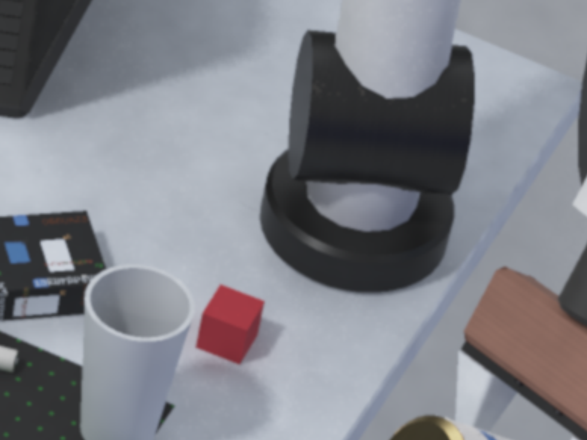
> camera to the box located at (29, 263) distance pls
Close to 209 cm.
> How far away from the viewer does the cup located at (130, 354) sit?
It's roughly 195 cm from the lens.
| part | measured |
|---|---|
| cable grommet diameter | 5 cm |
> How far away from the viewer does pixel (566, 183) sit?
The depth is 354 cm.
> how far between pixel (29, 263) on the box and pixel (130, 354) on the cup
Roughly 17 cm.
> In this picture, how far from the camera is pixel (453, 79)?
Roughly 210 cm from the viewpoint.
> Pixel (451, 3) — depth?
It's about 207 cm away.
